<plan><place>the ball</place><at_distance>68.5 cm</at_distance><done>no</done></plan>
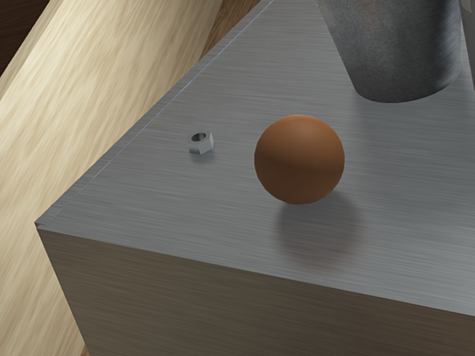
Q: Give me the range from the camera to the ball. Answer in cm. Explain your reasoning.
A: True size ~ 4.2 cm
Opposite edges: (254, 159), (344, 159)
Size in the image = 344 - 254 = 90 px
Focal length ~ 1190 px
Depth = focal length * true size / size in the image = 1190 * 4.2 / 90 = 55.5 cm
